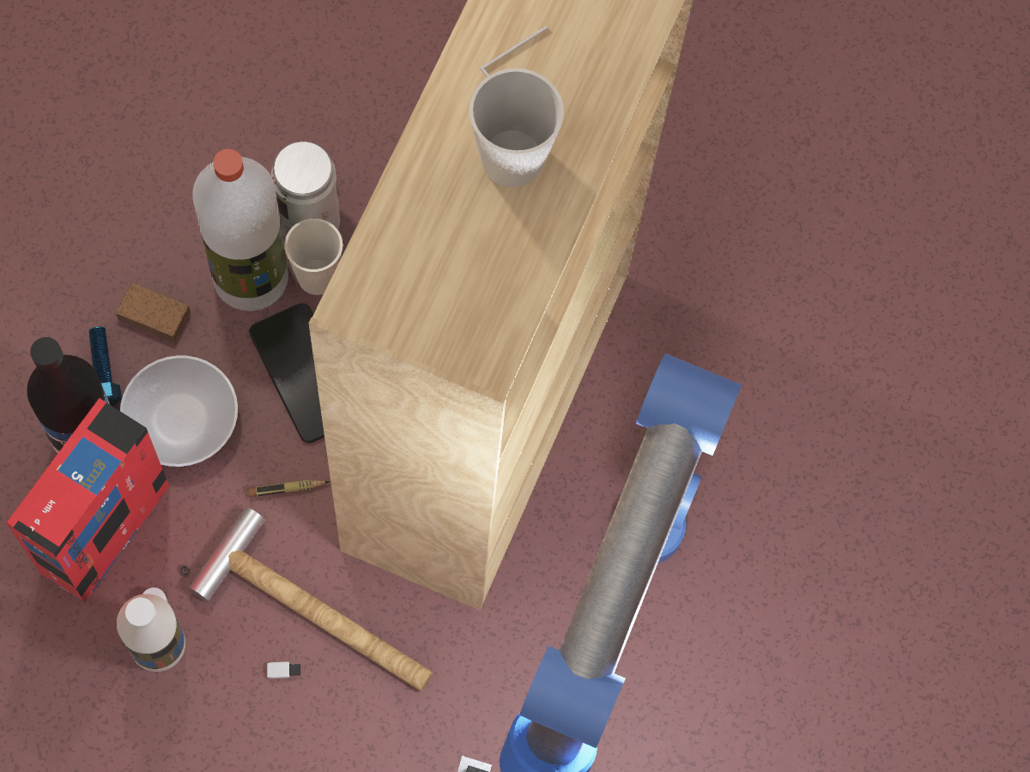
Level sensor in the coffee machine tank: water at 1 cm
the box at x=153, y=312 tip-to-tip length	8 cm
